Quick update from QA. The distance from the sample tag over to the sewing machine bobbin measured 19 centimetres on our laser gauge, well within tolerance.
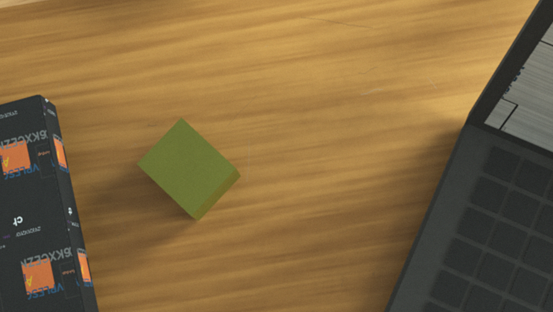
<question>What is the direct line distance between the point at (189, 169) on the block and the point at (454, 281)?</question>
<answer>15.9 centimetres</answer>
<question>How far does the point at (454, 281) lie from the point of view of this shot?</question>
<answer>46 centimetres</answer>
